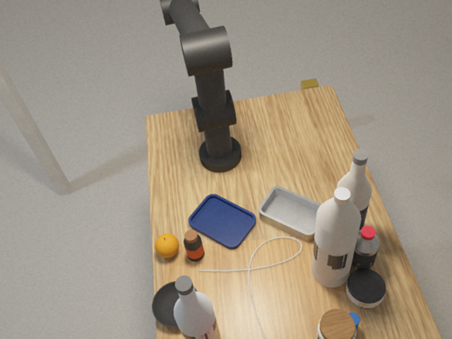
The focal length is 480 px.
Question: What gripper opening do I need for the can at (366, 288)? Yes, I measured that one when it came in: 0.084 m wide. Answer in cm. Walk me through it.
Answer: Real span ≈ 8.4 cm, as given
So the width is 8.4 cm.
